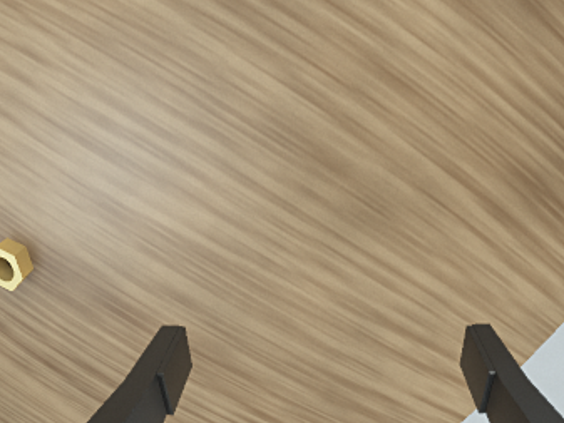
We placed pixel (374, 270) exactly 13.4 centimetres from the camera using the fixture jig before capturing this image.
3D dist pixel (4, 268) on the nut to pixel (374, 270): 12.7 centimetres
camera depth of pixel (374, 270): 13.4 centimetres
